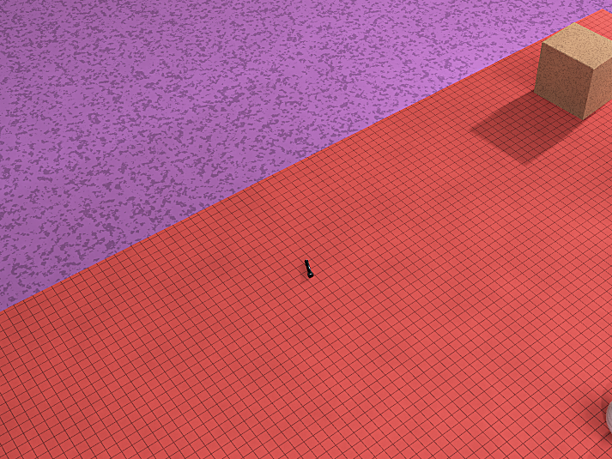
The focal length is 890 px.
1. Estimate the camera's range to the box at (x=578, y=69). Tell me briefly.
Looks like 102.1 centimetres.
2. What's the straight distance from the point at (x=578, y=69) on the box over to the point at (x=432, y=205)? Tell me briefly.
About 24.8 centimetres, straight-line.
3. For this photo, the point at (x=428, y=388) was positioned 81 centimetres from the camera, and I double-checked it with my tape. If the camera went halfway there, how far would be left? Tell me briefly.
Going by the figure you gave, it's 40.5 centimetres.
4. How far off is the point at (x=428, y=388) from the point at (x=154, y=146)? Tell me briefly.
I get 134 centimetres.
